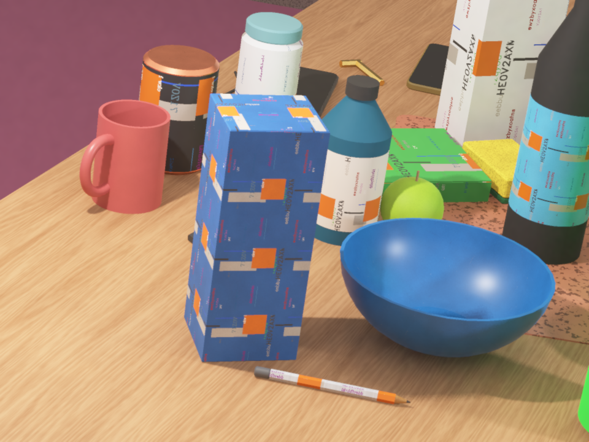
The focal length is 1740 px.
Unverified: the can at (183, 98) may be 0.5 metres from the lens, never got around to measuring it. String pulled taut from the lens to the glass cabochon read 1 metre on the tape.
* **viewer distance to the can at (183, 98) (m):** 1.7
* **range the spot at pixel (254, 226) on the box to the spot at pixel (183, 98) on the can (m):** 0.3
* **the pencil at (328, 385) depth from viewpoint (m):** 1.4
